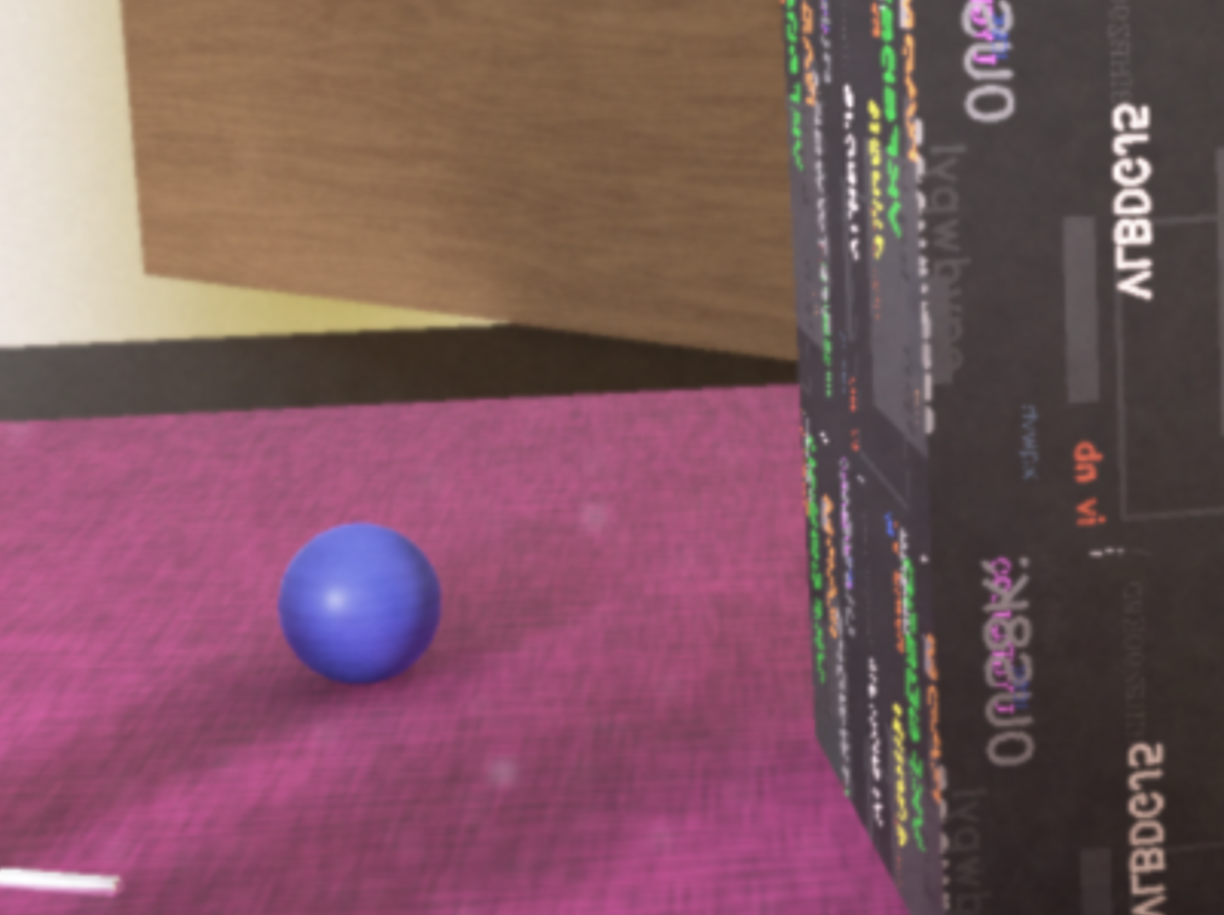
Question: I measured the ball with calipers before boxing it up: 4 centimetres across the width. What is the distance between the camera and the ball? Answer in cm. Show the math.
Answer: Actual span: about 4.0 cm (your figure)
Edge pixels: (279, 605), (441, 605)
Span in pixels = 441 - 279 = 162 px
Focal length: about 2900 px
Distance from the camera = focal length * actual span / span in pixels = 2900 * 4.0 / 162 = 71.6 cm
